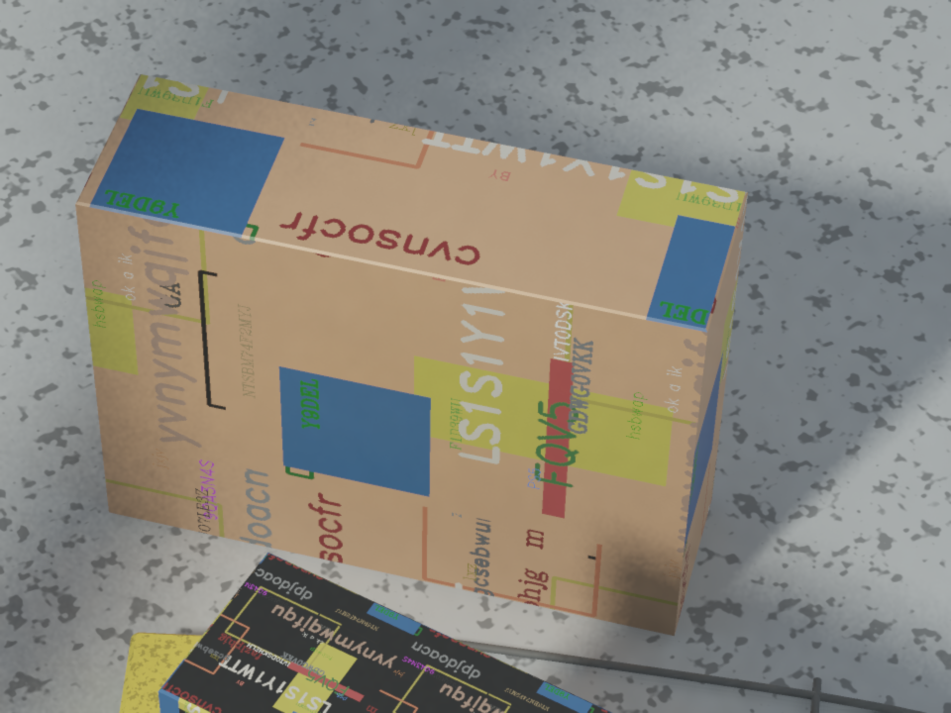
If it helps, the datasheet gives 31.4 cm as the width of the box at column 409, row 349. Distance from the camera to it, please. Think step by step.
Actual size ≈ 31.4 cm (your figure)
Edges: (85, 292), (720, 416)
Size in the image = √((720 − 85)² + (416 − 292)²) = 647 px
Focal length ≈ 3090 px
Depth = focal length × actual size ÷ size in the image = 3090 × 31.4 ÷ 647 = 150.0 cm
